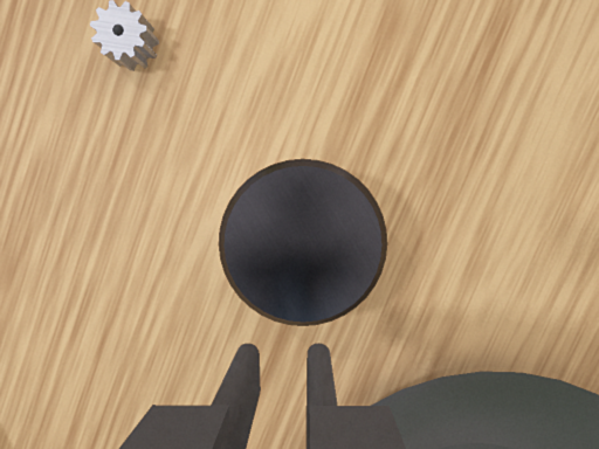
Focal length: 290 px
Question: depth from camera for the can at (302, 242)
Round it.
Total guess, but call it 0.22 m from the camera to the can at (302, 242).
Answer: 0.14 m.

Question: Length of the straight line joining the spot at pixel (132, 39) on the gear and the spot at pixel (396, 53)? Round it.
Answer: 0.14 m.

